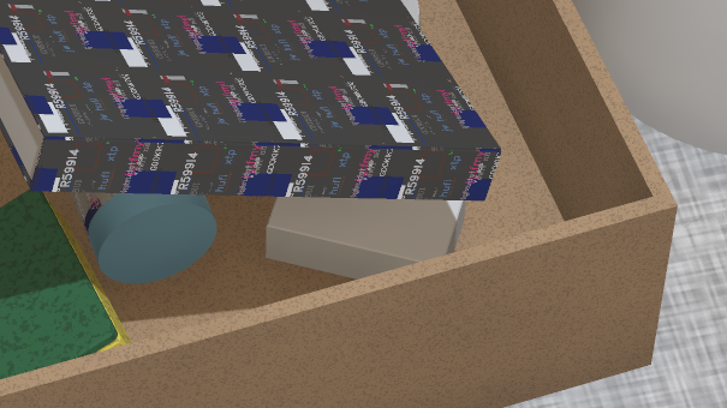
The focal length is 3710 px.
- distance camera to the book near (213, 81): 1.55 m
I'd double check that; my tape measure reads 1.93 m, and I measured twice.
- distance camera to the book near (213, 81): 1.93 m
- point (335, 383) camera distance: 1.98 m
